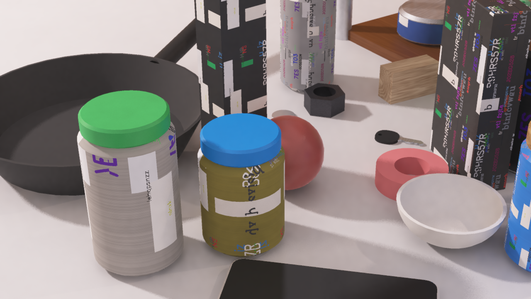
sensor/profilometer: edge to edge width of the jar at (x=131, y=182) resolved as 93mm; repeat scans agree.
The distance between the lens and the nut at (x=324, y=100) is 1113mm.
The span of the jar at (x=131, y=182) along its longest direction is 189mm.
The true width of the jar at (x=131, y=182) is 93mm.
